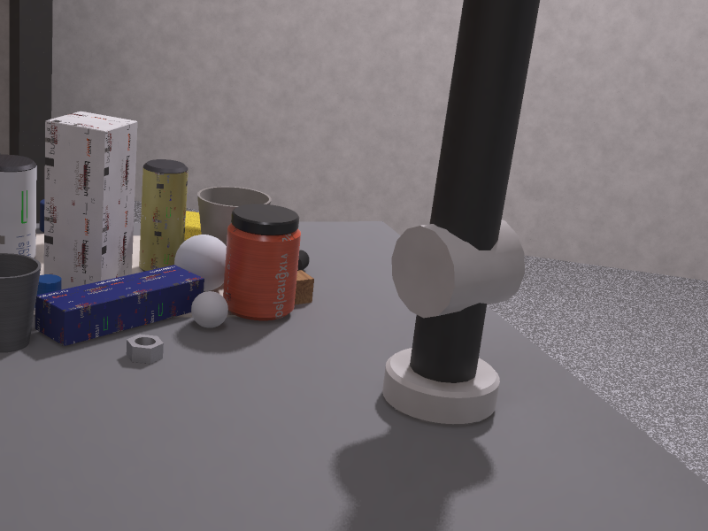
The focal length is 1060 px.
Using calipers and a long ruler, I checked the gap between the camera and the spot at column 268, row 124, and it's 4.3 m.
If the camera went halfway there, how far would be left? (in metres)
That comes to 2.15 m.
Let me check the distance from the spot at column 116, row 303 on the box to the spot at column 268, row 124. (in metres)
Straight line: 3.252 m.
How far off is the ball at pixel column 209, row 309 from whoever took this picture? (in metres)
The camera is 1.143 m from the ball at pixel column 209, row 309.
